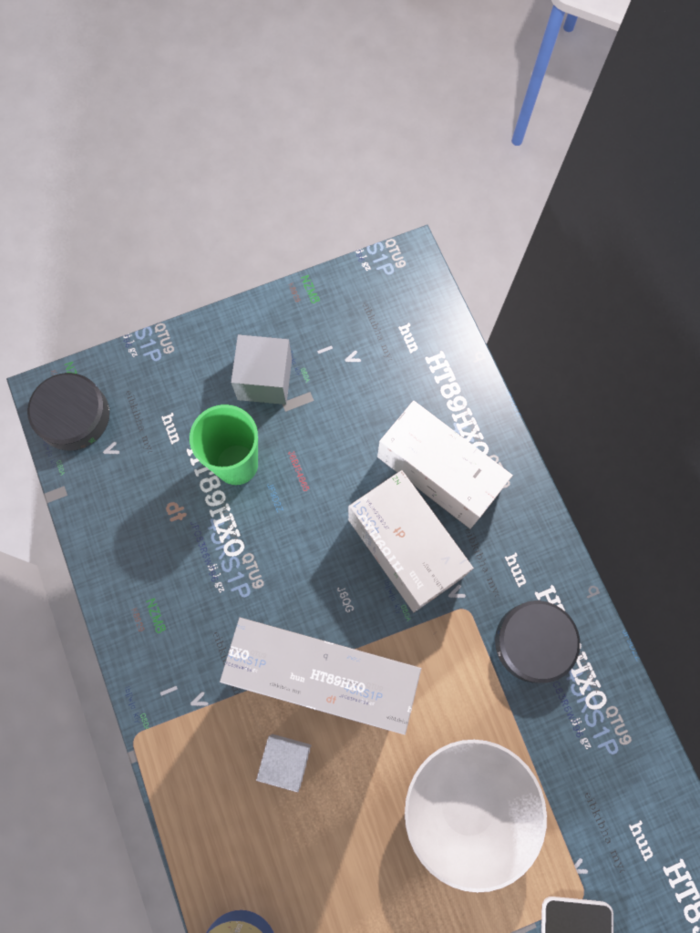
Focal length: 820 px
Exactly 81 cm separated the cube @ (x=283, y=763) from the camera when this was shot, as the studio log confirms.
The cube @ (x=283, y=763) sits 81 cm from the camera.
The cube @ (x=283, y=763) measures 4.3 cm across.
